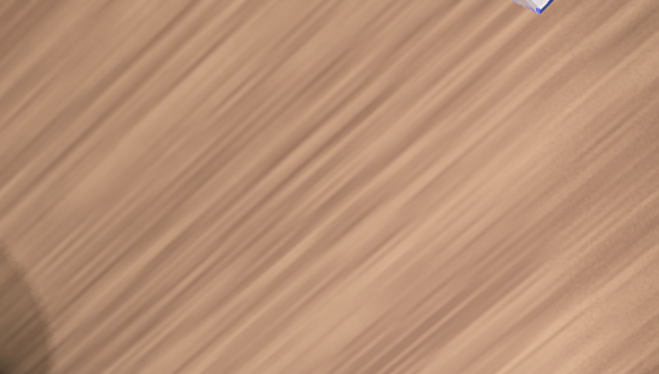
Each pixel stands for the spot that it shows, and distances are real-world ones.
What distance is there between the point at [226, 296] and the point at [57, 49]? 0.099 m
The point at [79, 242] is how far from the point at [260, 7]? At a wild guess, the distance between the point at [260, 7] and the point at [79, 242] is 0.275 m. 0.102 m
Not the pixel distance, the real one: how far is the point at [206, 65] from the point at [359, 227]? 0.074 m
